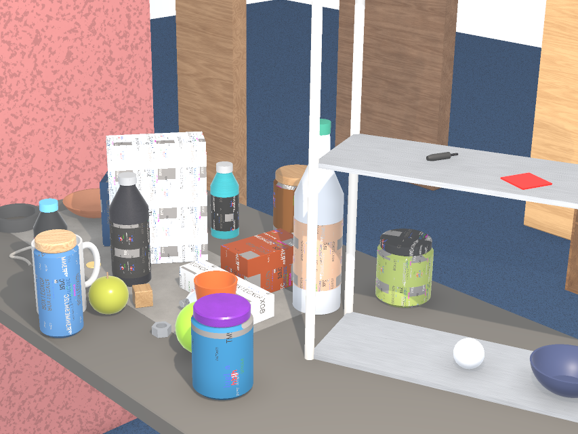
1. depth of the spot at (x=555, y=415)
4.5 feet
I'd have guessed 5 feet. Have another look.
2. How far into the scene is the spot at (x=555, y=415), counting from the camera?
4.5 feet
